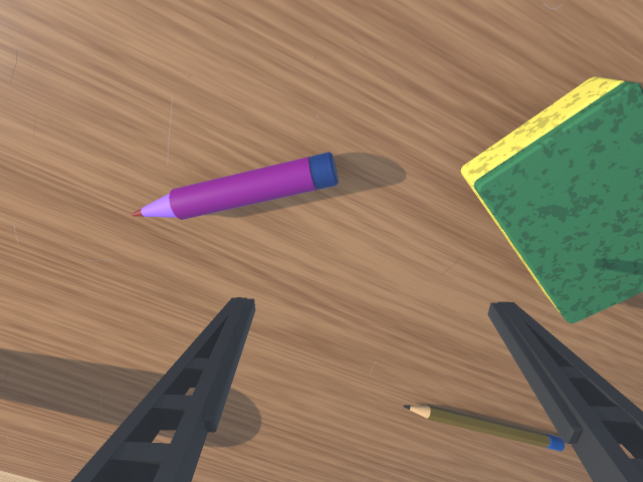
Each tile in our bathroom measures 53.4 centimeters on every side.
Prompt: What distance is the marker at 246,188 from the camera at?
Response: Approximately 15.5 centimeters.

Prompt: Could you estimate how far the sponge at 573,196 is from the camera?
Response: Approximately 13.9 centimeters.

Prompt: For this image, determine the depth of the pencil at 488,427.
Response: Approximately 24.1 centimeters.

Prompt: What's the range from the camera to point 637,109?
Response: Approximately 12.2 centimeters.

